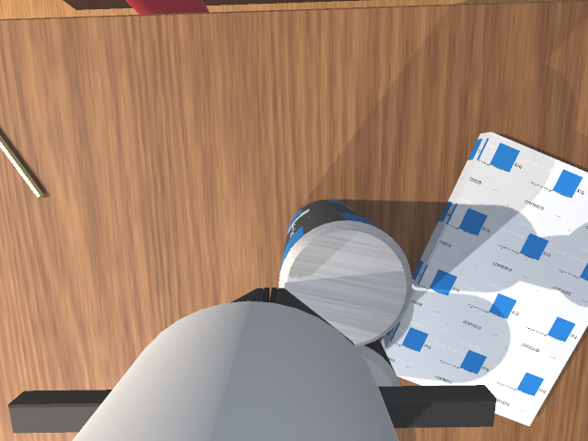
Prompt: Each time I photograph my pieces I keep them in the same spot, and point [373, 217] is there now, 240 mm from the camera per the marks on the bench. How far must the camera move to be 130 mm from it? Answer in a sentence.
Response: Going by the figure you gave, it's 110 mm.

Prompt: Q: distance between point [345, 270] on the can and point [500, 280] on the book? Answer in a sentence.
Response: It comes to 159 mm.

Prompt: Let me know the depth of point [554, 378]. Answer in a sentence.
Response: That's 243 mm.

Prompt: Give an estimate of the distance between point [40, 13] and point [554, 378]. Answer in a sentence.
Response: I get 1155 mm.

